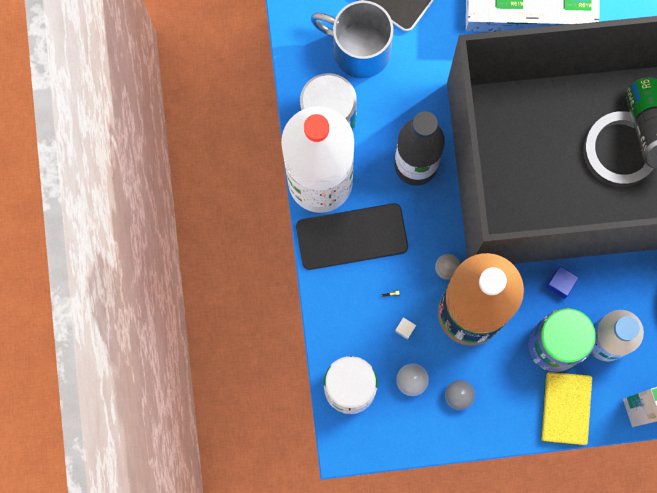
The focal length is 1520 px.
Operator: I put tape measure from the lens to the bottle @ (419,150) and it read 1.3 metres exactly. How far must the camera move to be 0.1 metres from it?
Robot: 1.2 metres
